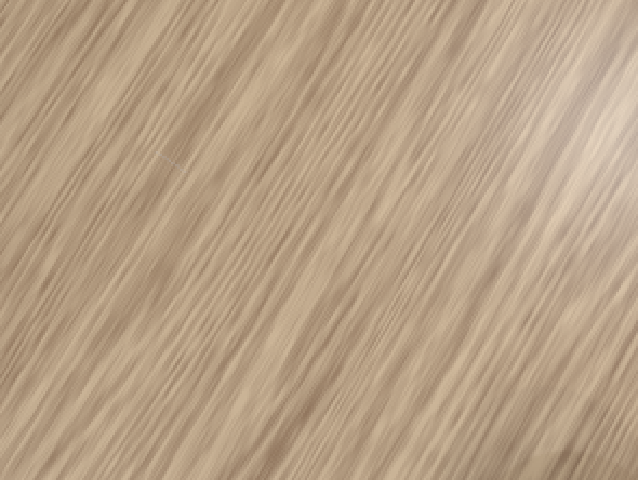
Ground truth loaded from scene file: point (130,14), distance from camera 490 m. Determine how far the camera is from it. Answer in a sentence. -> About 488 millimeters, going by the photo. Is 490 m a typo?
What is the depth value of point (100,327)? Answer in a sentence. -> That's 467 millimeters.
